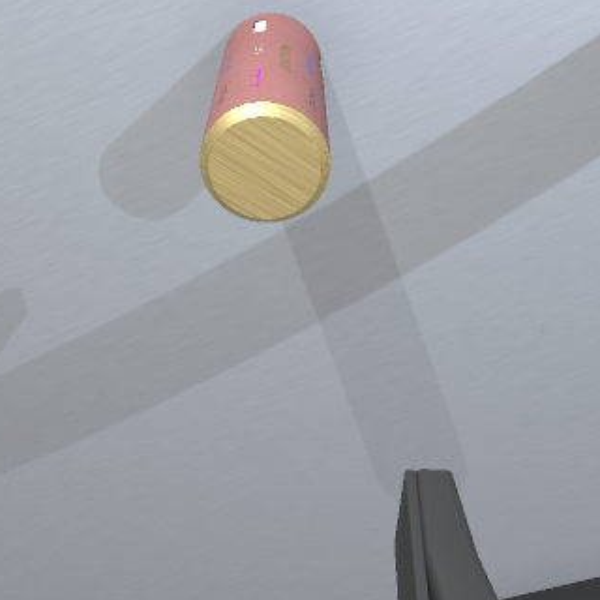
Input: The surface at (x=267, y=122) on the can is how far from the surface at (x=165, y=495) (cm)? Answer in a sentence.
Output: From the surface at (x=267, y=122) on the can to the surface at (x=165, y=495) it is 41.9 cm.
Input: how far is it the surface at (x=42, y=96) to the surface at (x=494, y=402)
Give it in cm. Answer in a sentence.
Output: The 3D distance between the surface at (x=42, y=96) and the surface at (x=494, y=402) comes to 37.8 cm.
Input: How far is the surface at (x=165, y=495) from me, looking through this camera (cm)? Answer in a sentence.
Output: Seen from the camera, the surface at (x=165, y=495) lies at a depth of 61.5 cm.
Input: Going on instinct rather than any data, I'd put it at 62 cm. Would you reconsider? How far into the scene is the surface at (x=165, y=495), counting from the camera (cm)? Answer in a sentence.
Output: In camera coordinates, the surface at (x=165, y=495) has a depth of 61.5 cm.
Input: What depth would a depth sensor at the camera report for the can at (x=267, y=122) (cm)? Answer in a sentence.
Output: The distance between the lens and the can at (x=267, y=122) is 28.1 cm.
